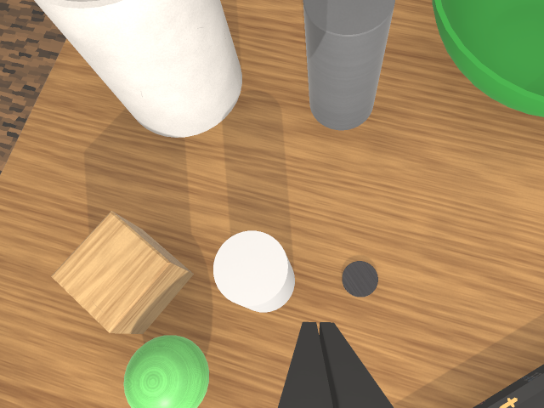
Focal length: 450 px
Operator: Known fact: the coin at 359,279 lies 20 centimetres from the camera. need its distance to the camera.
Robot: 20 centimetres
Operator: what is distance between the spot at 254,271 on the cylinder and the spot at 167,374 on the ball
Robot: ~5 centimetres
